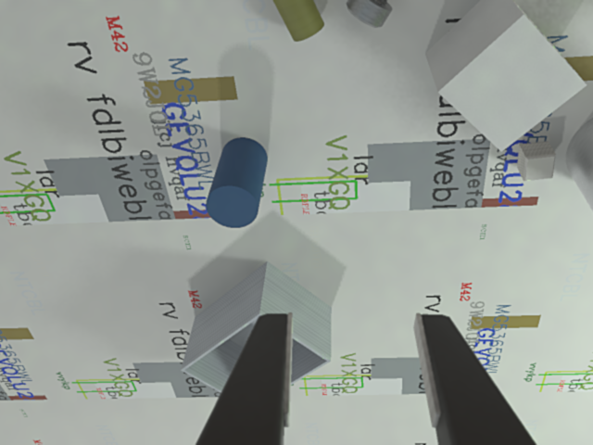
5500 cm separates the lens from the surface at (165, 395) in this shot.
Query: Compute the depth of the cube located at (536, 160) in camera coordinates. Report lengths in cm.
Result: 36.4 cm
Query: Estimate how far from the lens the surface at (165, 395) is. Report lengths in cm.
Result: I think there's been a mix-up: it looks like 58.7 cm, not 5500 cm.
